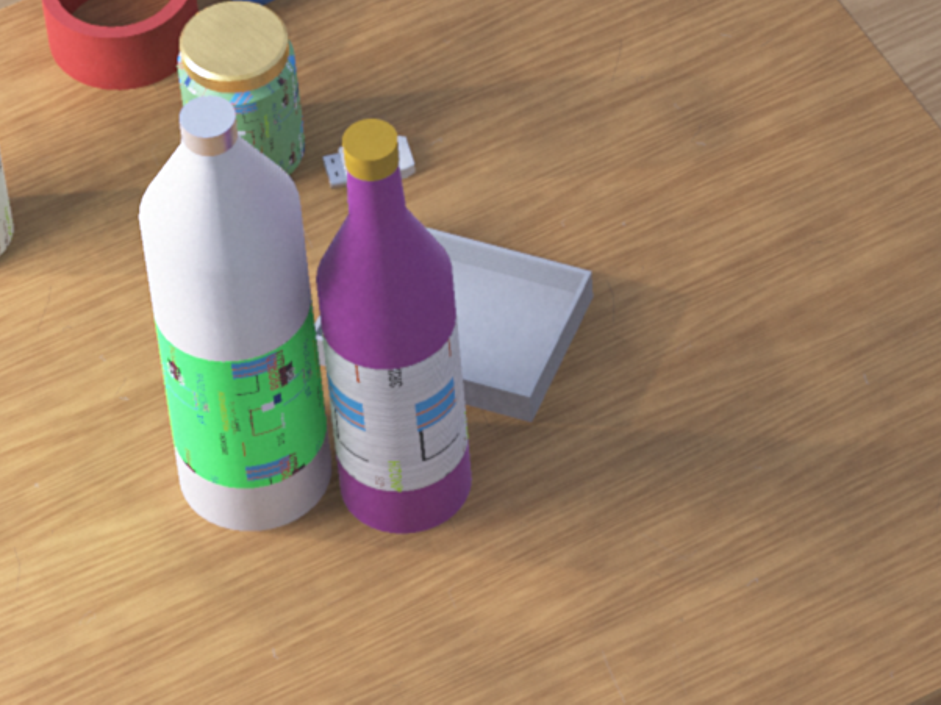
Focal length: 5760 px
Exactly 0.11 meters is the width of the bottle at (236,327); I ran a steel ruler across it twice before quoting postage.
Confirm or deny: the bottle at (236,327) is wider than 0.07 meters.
yes
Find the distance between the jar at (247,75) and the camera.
about 4.36 meters
